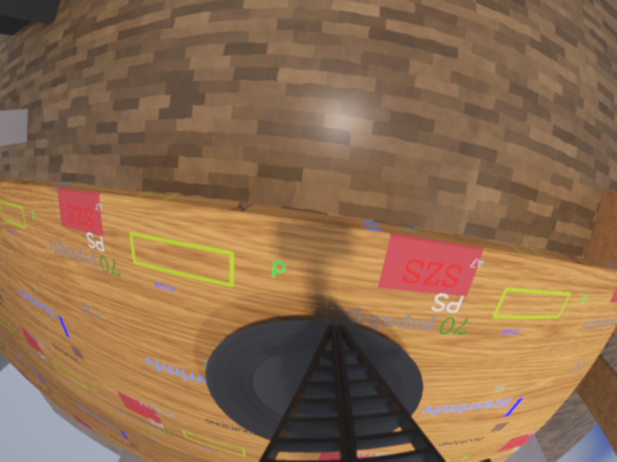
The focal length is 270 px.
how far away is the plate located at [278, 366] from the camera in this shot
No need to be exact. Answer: around 25 centimeters
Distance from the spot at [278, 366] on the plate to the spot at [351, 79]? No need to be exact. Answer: around 89 centimeters
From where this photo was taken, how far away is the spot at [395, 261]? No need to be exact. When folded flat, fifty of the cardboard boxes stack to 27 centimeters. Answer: around 21 centimeters
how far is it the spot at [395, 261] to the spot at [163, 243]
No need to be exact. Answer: around 20 centimeters
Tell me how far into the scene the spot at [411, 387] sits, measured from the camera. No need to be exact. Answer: around 23 centimeters
